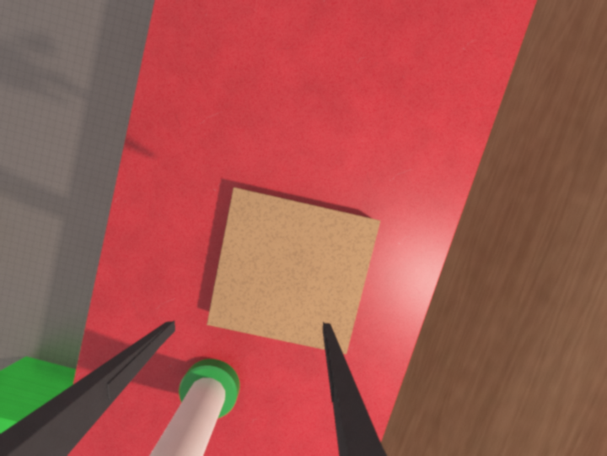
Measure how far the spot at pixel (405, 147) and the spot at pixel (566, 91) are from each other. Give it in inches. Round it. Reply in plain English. roughly 22 inches
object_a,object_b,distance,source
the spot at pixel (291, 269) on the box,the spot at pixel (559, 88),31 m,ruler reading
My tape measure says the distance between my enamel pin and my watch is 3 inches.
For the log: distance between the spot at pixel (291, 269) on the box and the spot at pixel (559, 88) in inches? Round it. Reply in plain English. It looks closer to 31 inches, so I'd double-check that 31 m.
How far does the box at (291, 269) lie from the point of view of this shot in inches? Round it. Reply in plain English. About 14 inches from the camera.
